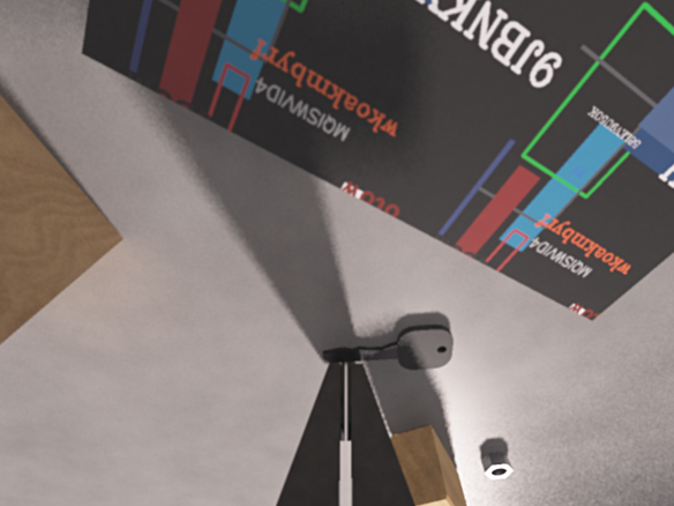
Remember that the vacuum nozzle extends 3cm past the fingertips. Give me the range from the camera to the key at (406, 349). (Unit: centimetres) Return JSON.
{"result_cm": 13.9}
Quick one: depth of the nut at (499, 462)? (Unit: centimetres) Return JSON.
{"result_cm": 17.7}
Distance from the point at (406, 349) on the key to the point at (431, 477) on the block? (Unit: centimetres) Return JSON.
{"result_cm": 6.1}
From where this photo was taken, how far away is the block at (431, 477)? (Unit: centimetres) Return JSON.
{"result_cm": 15}
